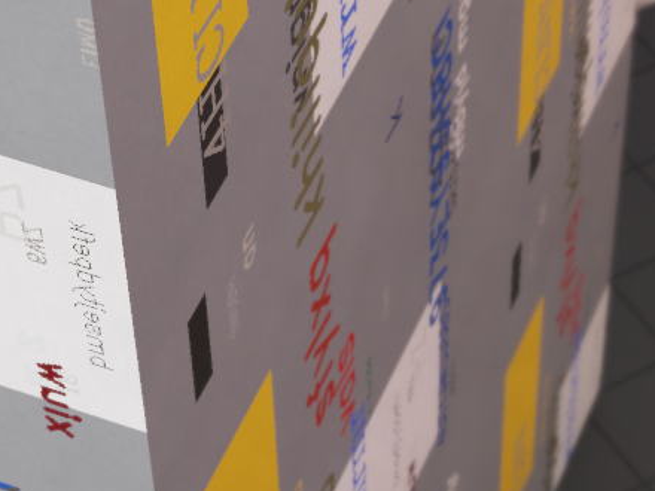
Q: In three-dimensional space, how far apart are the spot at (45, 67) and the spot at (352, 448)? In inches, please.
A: 5.8in.
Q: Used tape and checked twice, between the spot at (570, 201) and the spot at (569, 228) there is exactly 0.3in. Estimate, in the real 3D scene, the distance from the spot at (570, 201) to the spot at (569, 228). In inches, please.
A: 0.3in.
